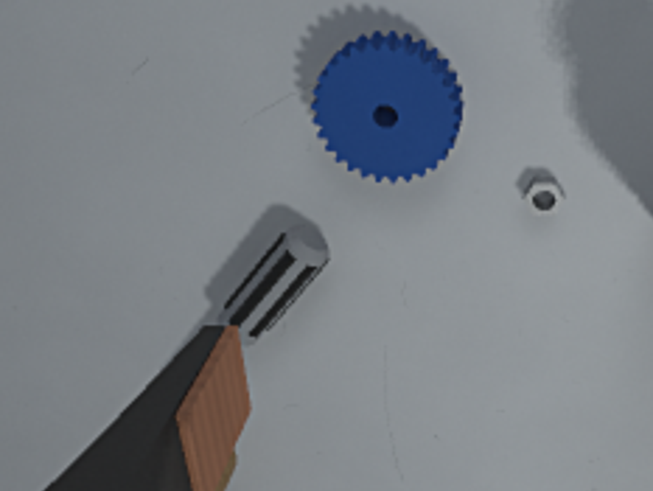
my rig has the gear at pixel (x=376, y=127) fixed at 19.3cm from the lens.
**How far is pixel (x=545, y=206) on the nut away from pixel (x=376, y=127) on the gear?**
5cm.

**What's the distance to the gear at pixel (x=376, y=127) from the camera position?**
19.3cm.

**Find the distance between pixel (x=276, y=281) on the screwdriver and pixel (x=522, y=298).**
6.9cm.

